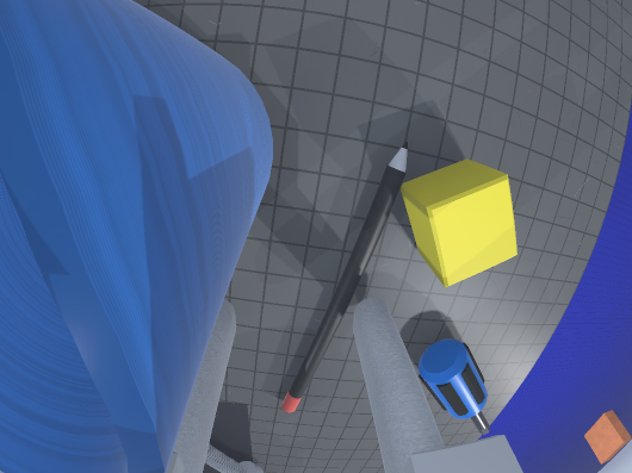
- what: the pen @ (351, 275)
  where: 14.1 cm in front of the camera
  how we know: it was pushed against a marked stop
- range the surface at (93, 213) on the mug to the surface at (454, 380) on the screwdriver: 17.2 cm
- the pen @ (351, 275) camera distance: 14.1 cm
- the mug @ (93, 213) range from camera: 1.5 cm
